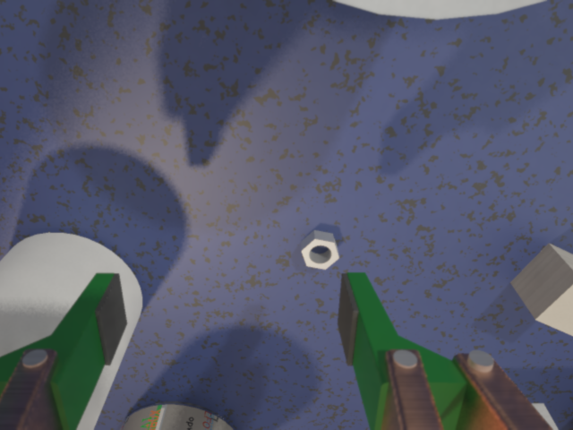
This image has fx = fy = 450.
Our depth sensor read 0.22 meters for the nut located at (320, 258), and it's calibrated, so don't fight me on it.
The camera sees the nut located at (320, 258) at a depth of 0.22 meters.
